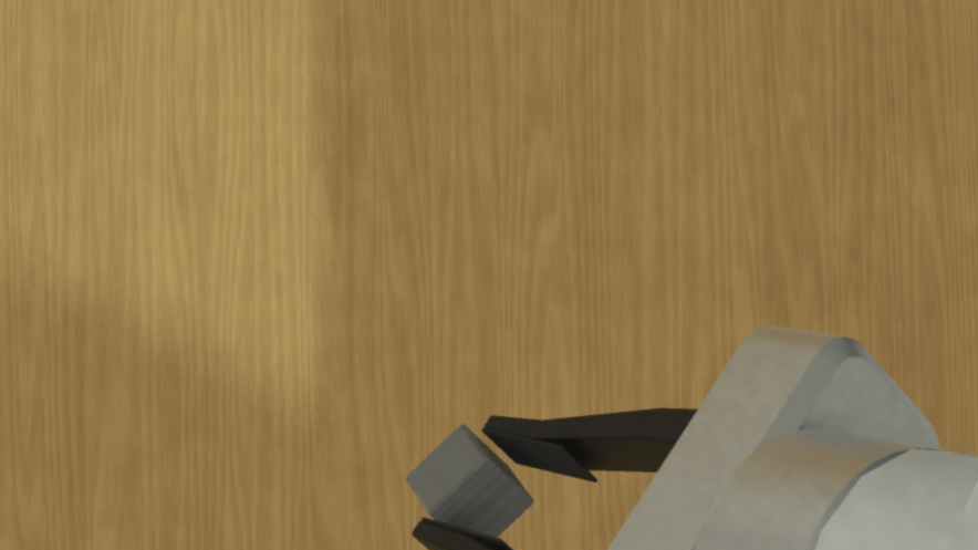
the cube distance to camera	0.711 meters
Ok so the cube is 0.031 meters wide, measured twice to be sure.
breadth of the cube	0.031 meters
